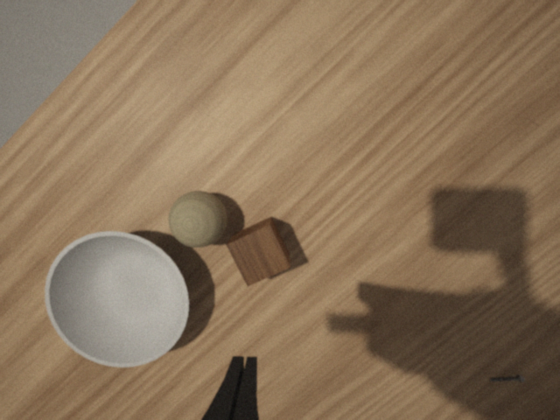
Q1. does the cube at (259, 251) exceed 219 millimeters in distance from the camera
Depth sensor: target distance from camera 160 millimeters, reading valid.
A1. no

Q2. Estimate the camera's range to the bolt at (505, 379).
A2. 194 millimeters

